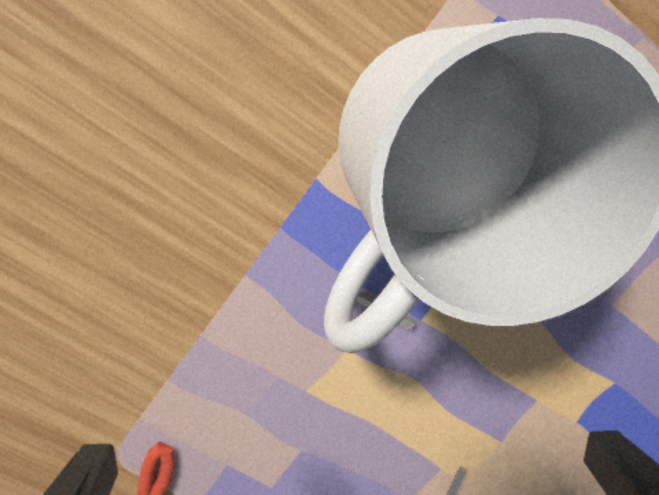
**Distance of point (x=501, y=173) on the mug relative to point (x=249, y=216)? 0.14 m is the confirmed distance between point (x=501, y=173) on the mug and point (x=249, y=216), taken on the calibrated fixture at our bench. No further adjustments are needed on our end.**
0.14 m

